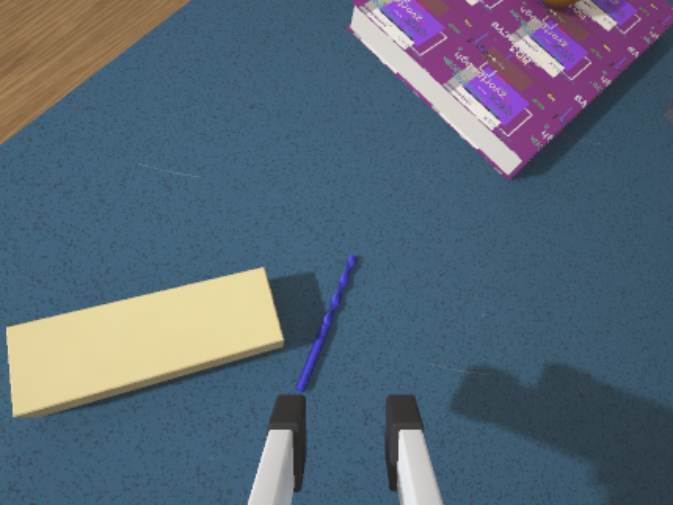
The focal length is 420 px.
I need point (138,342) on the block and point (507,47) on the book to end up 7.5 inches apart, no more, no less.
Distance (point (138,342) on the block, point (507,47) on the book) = 10.3 inches.
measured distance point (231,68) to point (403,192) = 4.8 inches.
